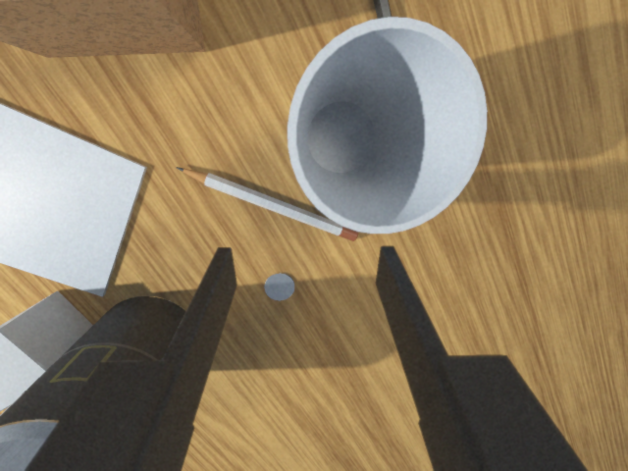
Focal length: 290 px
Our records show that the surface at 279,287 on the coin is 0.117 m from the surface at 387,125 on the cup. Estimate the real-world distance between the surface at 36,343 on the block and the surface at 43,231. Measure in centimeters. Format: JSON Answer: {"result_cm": 6.2}
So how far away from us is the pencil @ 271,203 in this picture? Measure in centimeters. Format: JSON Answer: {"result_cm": 17}
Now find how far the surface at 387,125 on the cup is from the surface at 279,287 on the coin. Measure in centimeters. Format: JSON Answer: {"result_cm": 11.7}
